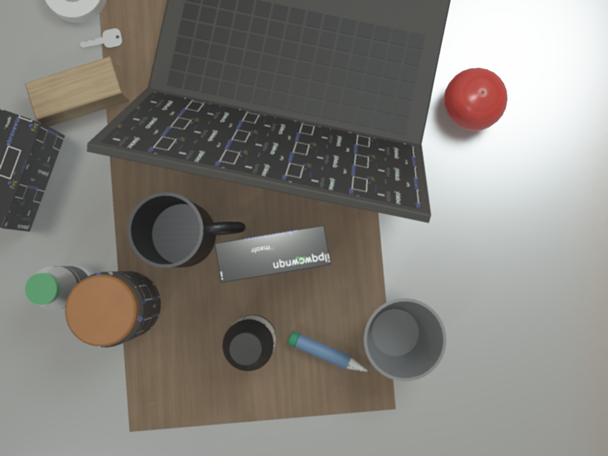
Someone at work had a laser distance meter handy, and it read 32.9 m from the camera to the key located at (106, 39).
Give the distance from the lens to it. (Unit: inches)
About 32.9 inches, going by the photo. Is 32.9 m a typo?
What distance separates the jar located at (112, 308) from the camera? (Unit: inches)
Roughly 27.9 inches
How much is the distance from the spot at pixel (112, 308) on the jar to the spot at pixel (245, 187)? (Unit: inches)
Roughly 8.1 inches
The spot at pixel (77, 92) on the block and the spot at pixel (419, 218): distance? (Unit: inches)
Roughly 15.2 inches
